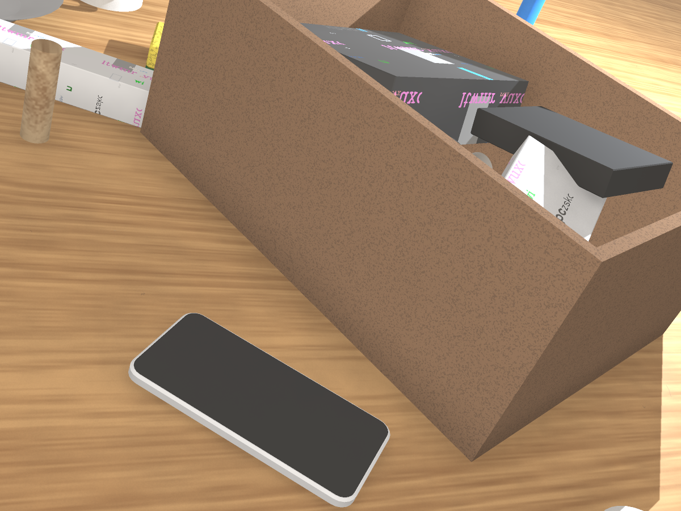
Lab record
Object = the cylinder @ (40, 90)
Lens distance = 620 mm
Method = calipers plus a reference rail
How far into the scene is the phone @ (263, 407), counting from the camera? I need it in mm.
495 mm
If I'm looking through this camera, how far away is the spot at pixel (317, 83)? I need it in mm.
553 mm
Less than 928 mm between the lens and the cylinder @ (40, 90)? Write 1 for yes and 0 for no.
1
